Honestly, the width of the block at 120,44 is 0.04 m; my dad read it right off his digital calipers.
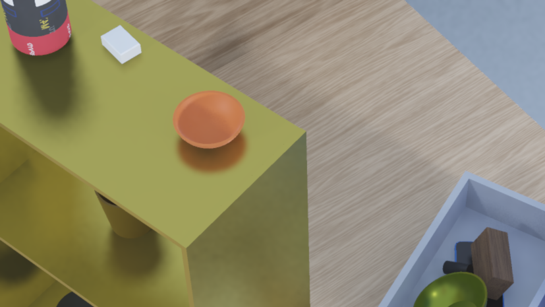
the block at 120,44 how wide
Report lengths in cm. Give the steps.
Physical size = 4.0 cm (from the question)
No estimate is needed, so the answer is 4.0 cm.
